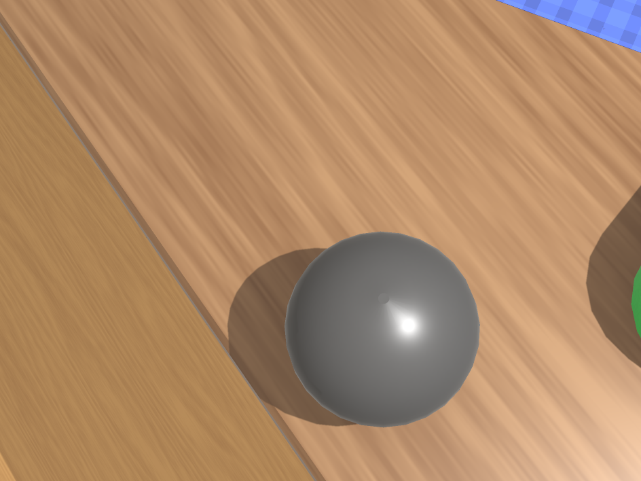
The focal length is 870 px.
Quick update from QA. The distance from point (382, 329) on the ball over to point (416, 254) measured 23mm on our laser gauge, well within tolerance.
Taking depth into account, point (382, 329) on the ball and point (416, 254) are 23mm apart.
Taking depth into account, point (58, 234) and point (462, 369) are 873mm apart.
